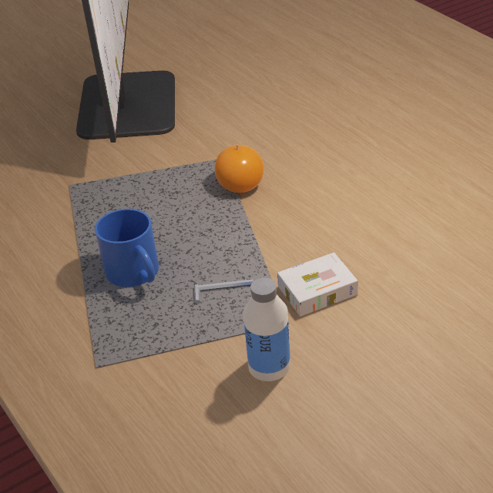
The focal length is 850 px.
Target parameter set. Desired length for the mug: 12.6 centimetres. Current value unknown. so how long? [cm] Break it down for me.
Depth ≈ 119.5 cm
Edge pixels: (119, 209), (134, 285)
Size in the image = √((134 - 119)² + (285 - 209)²) = 77 px
Physical size = depth × size in the image / focal length = 119.5 × 77 / 850 = 10.8 cm
